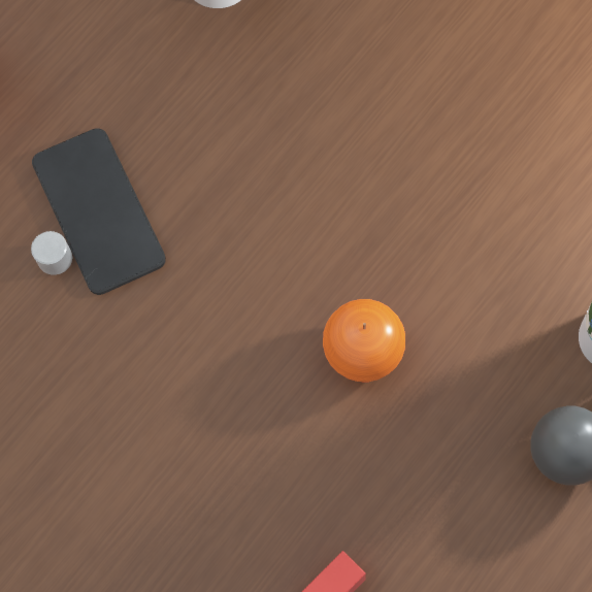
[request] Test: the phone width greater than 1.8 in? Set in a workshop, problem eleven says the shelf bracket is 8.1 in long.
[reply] Yes
